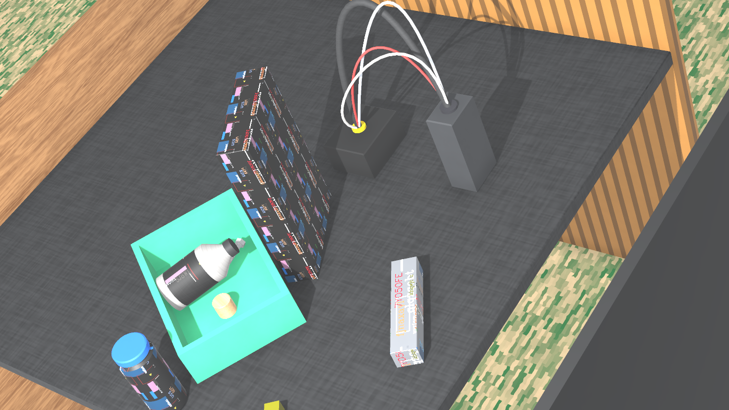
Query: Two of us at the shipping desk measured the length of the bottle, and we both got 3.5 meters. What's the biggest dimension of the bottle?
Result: 3.5 meters can't be right. It looks like about 0.15 meters.
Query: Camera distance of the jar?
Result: about 1.96 meters
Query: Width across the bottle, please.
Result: about 0.07 meters
